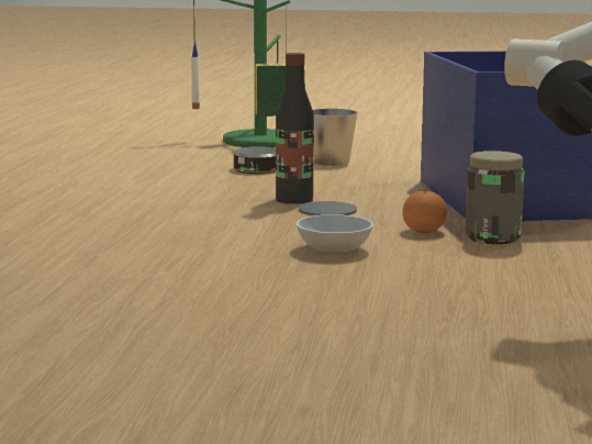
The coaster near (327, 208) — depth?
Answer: Depth: 6ft.
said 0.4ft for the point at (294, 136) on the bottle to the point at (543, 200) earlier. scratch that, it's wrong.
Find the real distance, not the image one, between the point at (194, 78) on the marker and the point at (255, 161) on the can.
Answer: Roughly 1.2ft.
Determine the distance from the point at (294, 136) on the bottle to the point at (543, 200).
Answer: It's about 1.3ft.
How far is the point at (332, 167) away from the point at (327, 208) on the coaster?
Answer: It's about 1.1ft.
